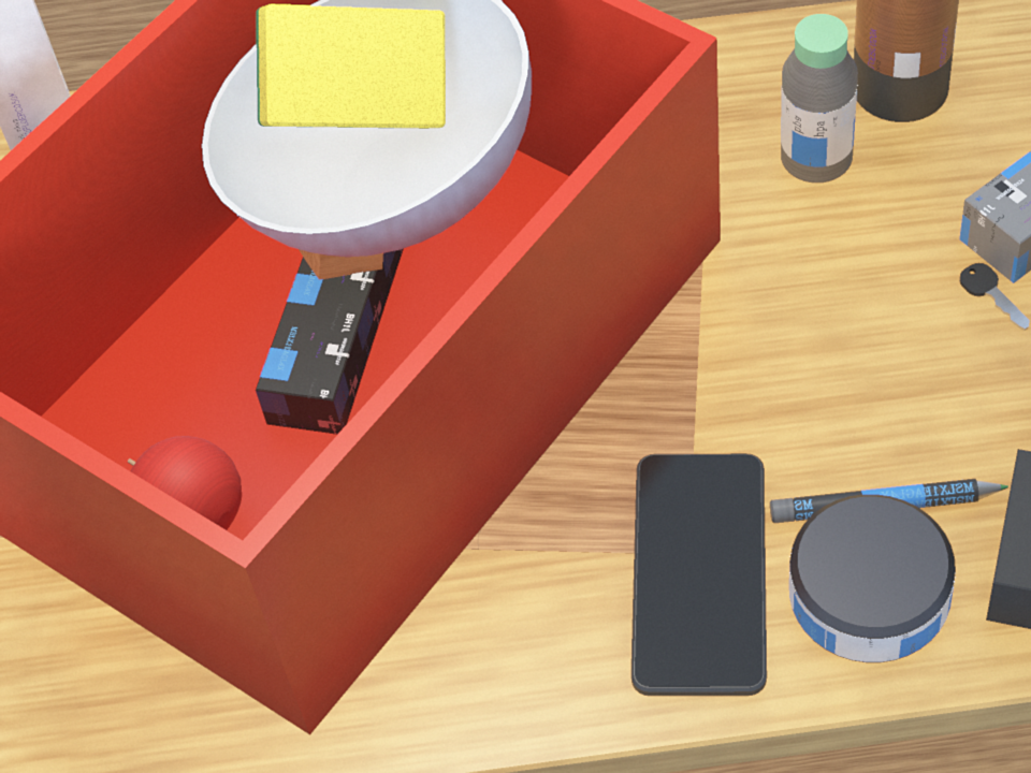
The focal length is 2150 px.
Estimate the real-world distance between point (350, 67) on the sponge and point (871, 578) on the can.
It's about 38 centimeters.
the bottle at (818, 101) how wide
My estimate is 4 centimeters.
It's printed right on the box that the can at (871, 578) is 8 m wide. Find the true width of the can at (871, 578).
That 8 m doesn't fit this picture. I'd estimate 8 centimeters.
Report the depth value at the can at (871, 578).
109 centimeters or so.
